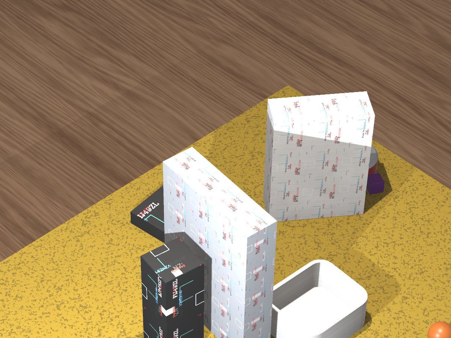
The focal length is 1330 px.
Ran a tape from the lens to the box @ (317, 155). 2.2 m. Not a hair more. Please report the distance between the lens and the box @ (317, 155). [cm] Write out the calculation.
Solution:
Distance from the camera ≈ 220.0 cm, as given
No estimate is needed, so the answer is 220.0 cm.
